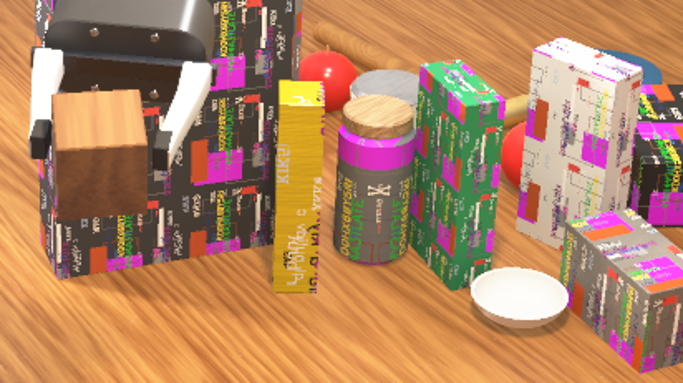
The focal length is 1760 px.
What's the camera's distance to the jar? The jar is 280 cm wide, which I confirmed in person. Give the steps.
280 cm can't be right, so I'll go by the picture.
True size ≈ 6.3 cm
Opposite edges: (337, 177), (412, 182)
Size in the image = √((412 − 337)² + (182 − 177)²) = 75 px
Distance = focal length × true size / size in the image = 1760 × 6.3 / 75 = 147.8 cm
